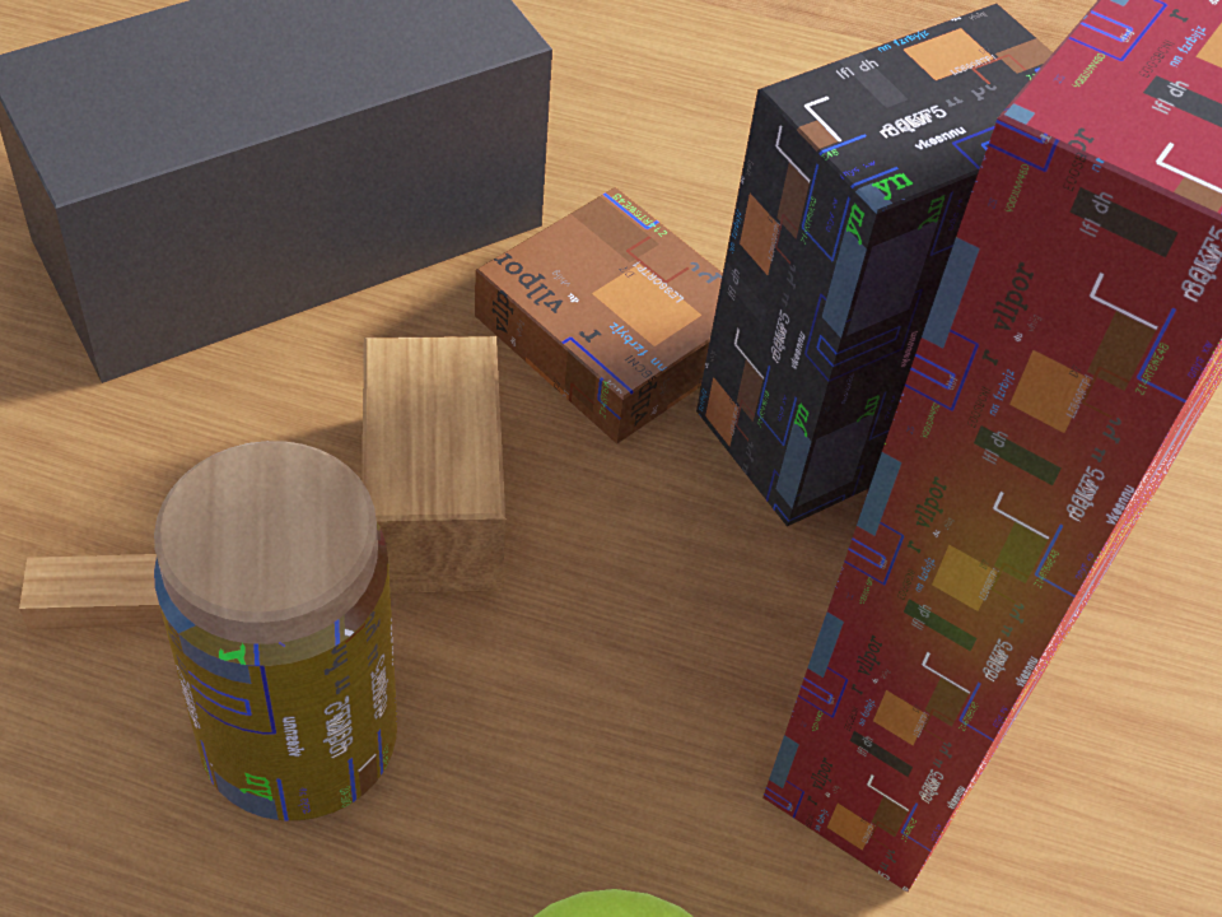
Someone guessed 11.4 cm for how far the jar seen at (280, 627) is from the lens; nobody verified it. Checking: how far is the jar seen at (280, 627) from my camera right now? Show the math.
Physical size ≈ 6.2 cm
Endpoints: (175, 659), (390, 601)
Size in the image = sqrt((390 - 175)^2 + (659 - 601)^2) = 223 px
Focal length ≈ 1630 px
Distance = focal length * physical size / size in the image = 1630 * 6.2 / 223 = 45.3 cm
